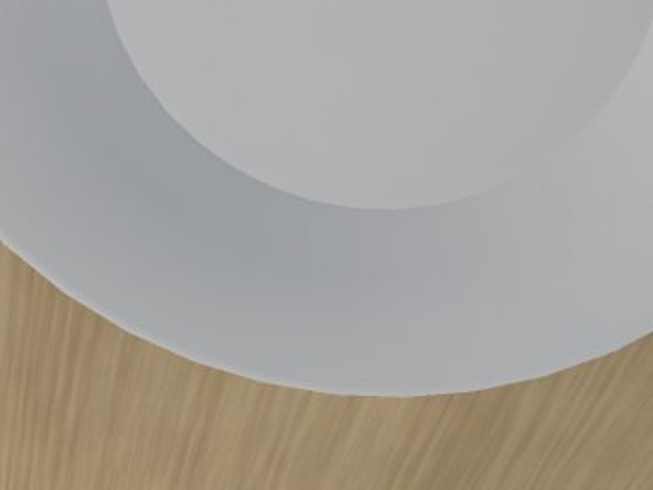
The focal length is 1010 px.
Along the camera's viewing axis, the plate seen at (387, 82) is 21.3 centimeters out.
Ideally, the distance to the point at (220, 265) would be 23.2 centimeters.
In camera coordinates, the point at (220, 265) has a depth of 23.4 centimeters.
